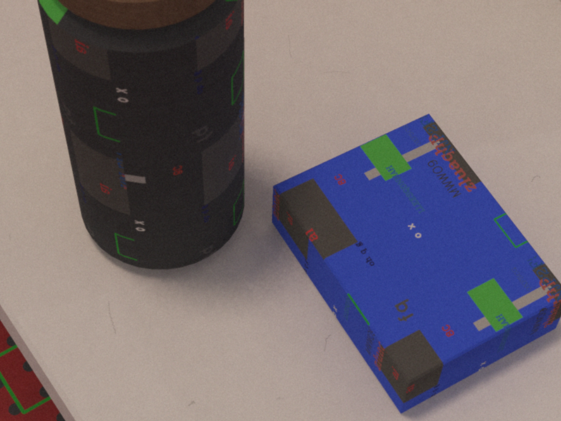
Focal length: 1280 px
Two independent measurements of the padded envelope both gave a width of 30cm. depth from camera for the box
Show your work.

Actual size ≈ 7.3 cm
Opposite edges: (333, 311), (496, 201)
Size in pixels = √((496 − 333)² + (311 − 201)²) = 197 px
Depth = focal length × actual size / size in pixels = 1280 × 7.3 / 197 = 47.4 cm
